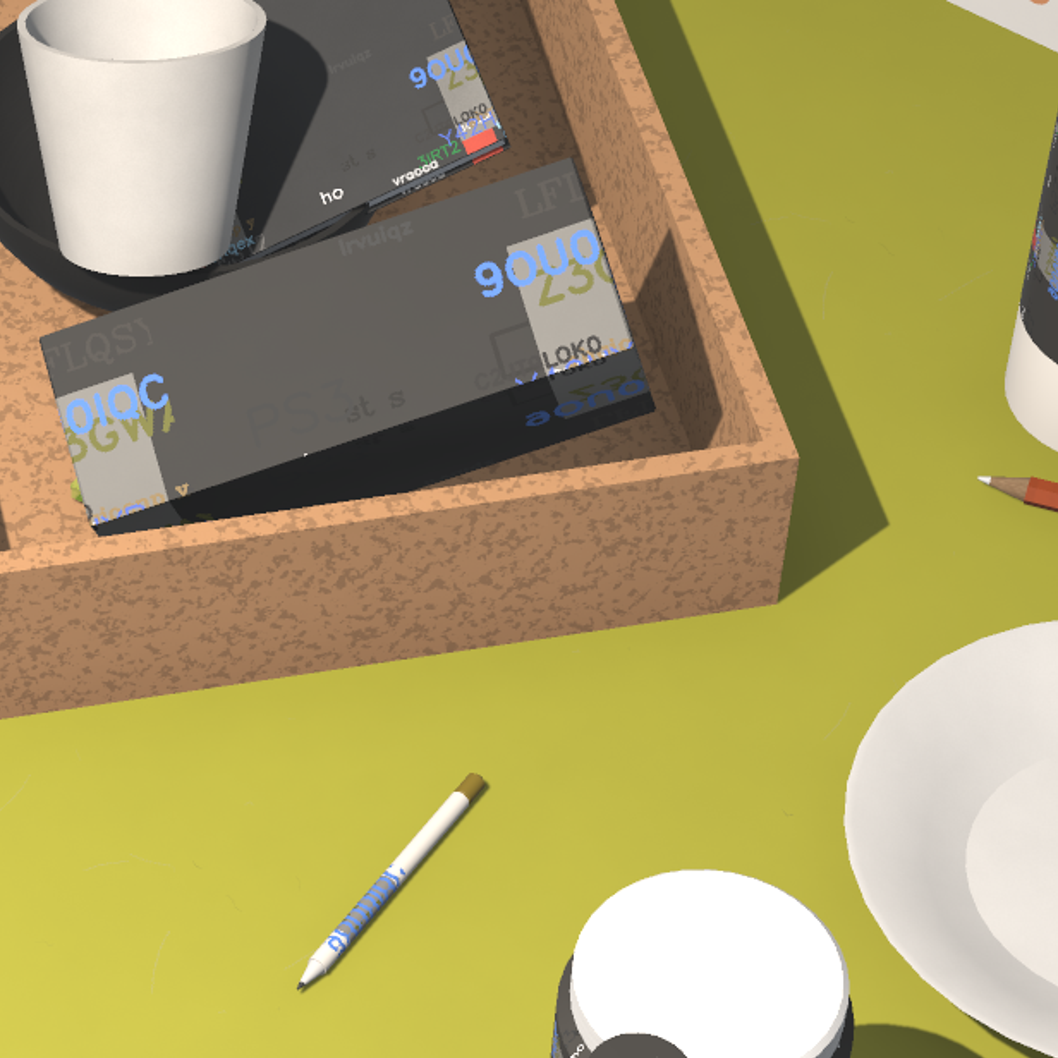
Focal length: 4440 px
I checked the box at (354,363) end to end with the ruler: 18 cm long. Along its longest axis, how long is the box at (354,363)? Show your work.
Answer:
Real size ≈ 18.0 cm (from the question)
No estimate is needed, so the answer is 18.0 cm.
